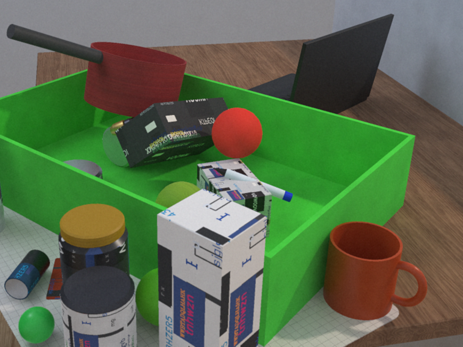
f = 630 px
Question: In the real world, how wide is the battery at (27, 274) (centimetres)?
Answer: 3.2 cm.

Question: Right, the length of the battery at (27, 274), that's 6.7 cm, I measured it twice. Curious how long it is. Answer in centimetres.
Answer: 6.7 cm.

